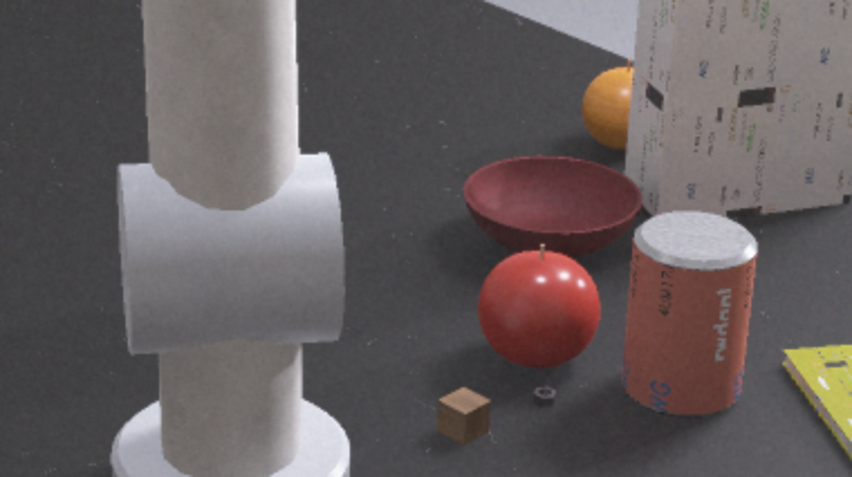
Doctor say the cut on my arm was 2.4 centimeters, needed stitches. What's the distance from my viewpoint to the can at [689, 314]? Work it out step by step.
True size: about 12.4 cm
Opposite edges: (676, 414), (698, 214)
Size in the image = sqrt((698 - 676)^2 + (414 - 214)^2) = 201 px
Focal length: about 2050 px
Depth = focal length * true size / size in the image = 2050 * 12.4 / 201 = 126.5 cm
